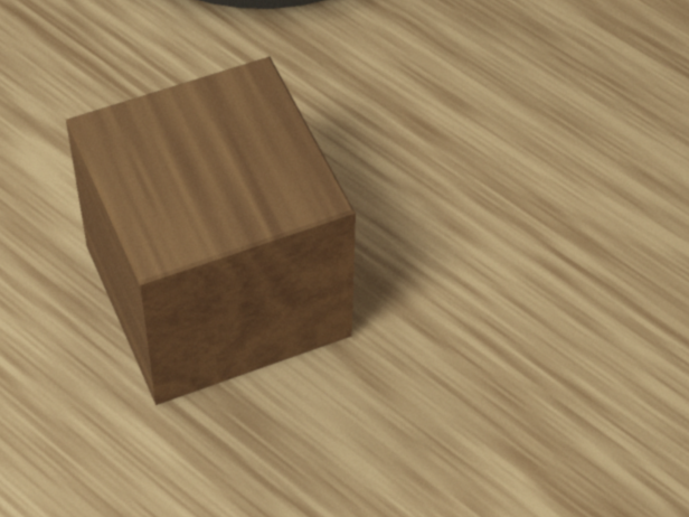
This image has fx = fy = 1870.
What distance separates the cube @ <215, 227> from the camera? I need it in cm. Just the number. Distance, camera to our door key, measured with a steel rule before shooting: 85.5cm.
35.2
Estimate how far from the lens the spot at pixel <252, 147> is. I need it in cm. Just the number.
36.4
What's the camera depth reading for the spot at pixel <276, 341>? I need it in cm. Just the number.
37.9
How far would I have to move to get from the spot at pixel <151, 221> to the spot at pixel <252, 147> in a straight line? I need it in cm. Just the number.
2.6
